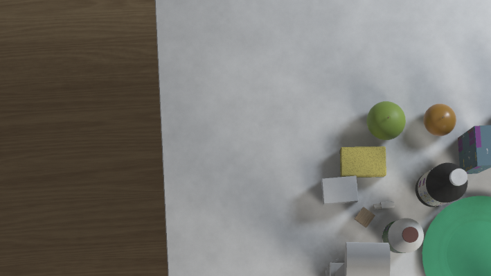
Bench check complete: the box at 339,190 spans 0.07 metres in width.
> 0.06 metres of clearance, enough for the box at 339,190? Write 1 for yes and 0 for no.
0
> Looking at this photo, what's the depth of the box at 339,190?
1.74 metres
